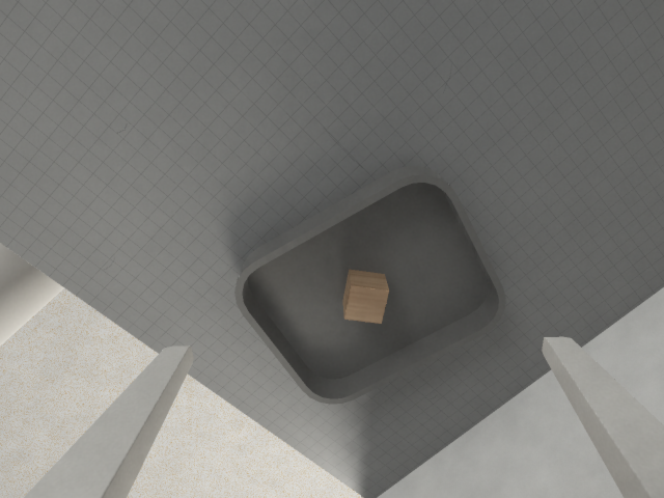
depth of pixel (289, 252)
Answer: 360 mm
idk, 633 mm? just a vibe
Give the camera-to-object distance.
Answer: 360 mm
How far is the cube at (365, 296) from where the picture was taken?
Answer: 343 mm
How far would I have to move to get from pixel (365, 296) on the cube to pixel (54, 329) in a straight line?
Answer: 1165 mm
